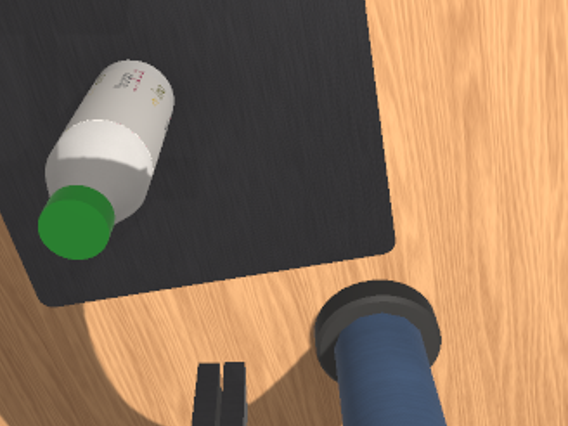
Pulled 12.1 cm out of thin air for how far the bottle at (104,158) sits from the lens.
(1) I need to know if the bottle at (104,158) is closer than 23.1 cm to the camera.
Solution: No
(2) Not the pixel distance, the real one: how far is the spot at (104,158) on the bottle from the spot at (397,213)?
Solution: The distance from the spot at (104,158) on the bottle to the spot at (397,213) is 22.4 cm.
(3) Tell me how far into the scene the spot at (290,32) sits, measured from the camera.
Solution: The depth of the spot at (290,32) is 41.1 cm.
